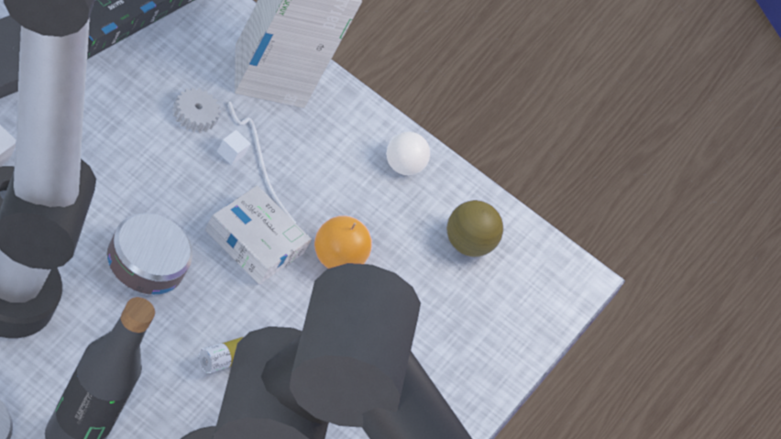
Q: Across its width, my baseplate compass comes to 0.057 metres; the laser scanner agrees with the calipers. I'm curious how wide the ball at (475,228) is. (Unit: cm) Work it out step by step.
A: Depth ≈ 491.7 cm
Edge pixels: (455, 208), (494, 248)
Span in pixels = √((494 - 455)² + (248 - 208)²) = 56 px
Focal length ≈ 4620 px
Real span = depth × span in pixels / focal length = 491.7 × 56 / 4620 = 6.0 cm
